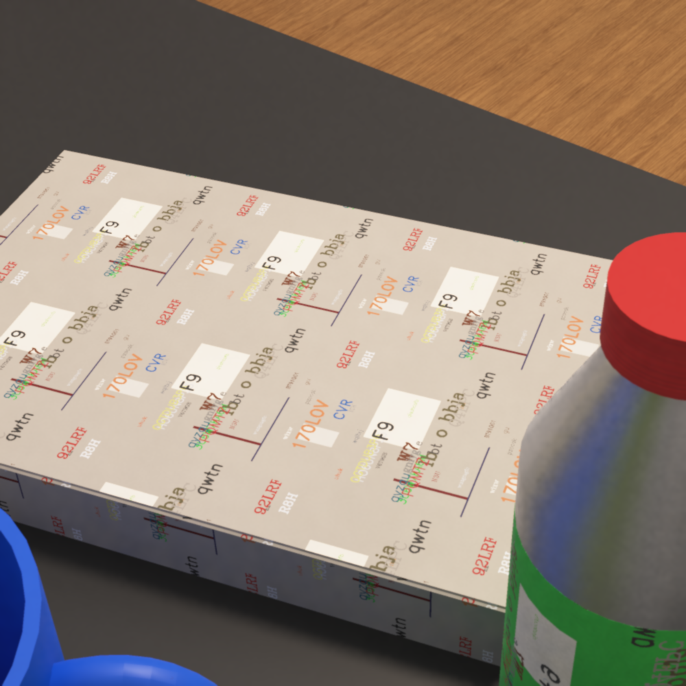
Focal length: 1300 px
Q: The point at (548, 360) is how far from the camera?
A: Measured from the camera, the point at (548, 360) is 39.3 cm away.
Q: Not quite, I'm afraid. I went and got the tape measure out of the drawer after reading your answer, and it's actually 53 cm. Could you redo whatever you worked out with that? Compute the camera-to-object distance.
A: Measured from the camera, the point at (548, 360) is 53 cm away.
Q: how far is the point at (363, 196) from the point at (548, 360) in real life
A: The segment joining the point at (548, 360) and the point at (363, 196) has a length of 18.3 cm.
